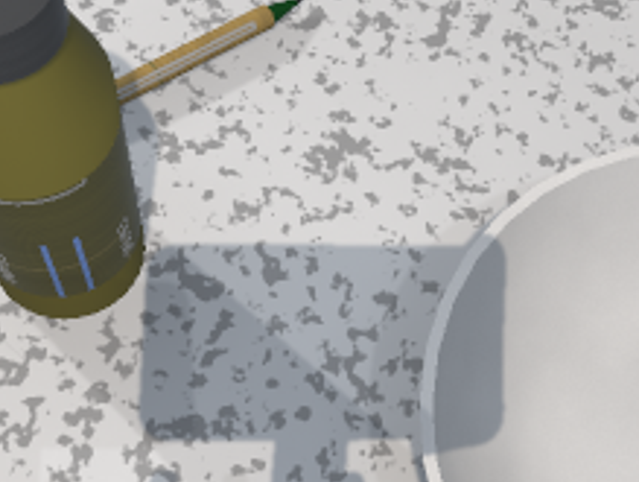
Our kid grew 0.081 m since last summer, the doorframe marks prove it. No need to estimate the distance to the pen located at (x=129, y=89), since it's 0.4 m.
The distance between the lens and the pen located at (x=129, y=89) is 0.4 m.
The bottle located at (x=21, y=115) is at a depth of 0.262 m.
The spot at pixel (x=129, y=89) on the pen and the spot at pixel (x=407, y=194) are 0.118 m apart.
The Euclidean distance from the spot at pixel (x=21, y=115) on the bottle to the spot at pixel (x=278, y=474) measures 0.152 m.
